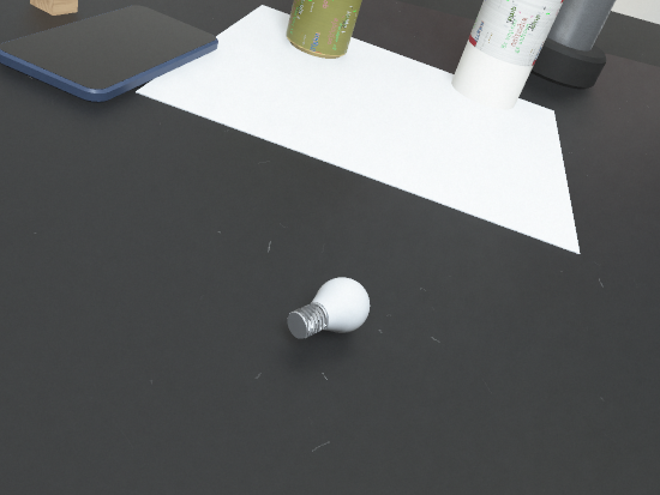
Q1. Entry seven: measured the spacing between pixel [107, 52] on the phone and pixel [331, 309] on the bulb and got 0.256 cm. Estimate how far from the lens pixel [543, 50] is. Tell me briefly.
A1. 0.672 m, roughly.

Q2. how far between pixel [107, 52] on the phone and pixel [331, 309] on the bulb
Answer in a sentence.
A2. 0.256 cm can't be right. It looks like about 0.256 m.

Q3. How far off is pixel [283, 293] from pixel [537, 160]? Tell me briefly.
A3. ~0.285 m

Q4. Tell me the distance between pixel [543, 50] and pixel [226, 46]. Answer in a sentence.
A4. My estimate is 0.342 m.

